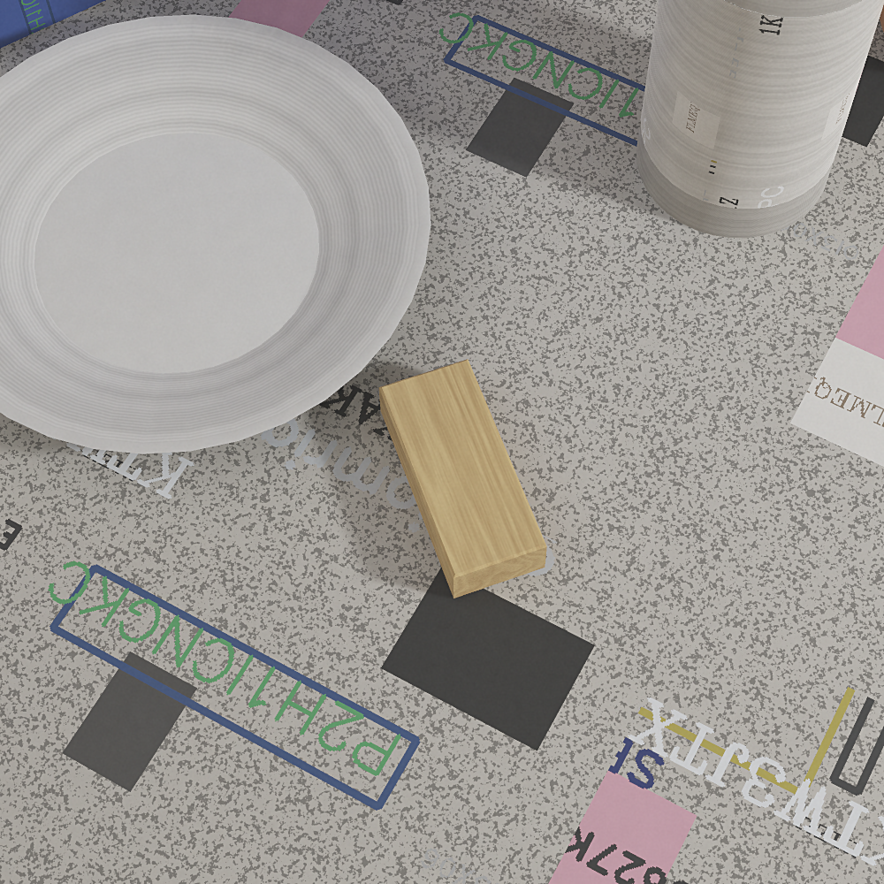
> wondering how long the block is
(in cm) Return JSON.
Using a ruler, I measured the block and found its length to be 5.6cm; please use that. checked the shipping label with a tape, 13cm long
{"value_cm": 5.6}
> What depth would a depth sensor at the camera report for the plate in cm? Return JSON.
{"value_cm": 47.2}
